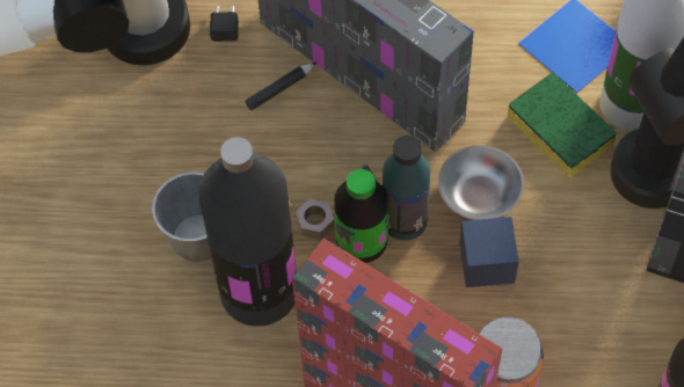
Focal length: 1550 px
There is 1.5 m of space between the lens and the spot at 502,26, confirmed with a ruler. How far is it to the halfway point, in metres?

0.75 m

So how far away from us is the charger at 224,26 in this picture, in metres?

1.48 m

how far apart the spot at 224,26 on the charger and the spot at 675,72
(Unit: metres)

0.45 m

